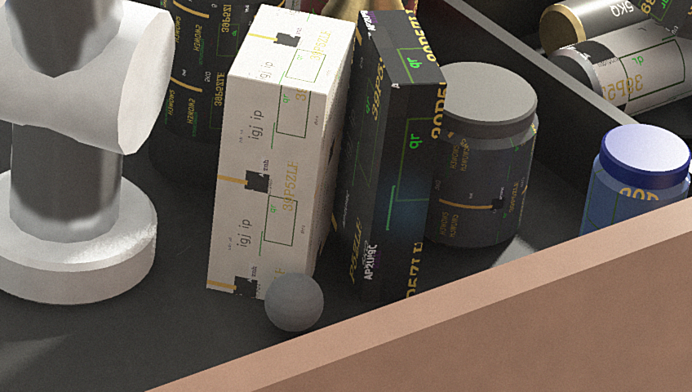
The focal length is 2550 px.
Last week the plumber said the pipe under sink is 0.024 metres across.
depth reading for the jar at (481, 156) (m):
1.76
